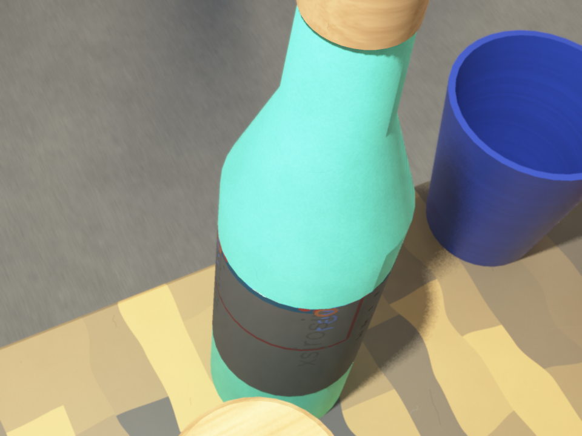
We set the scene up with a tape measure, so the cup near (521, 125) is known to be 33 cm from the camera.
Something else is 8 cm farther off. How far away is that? 41 cm
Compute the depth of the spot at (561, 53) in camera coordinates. about 30.2 cm
